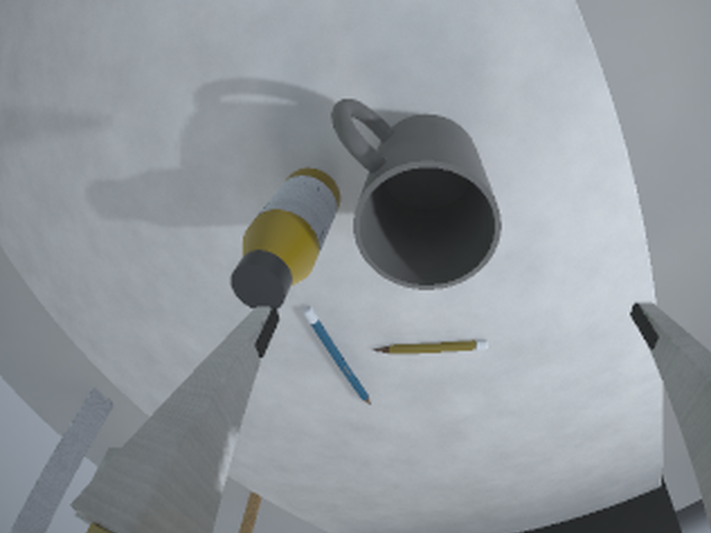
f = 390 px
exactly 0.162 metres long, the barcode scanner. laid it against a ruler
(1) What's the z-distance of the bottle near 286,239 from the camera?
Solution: 0.205 metres
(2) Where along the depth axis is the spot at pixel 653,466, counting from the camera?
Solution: 0.497 metres
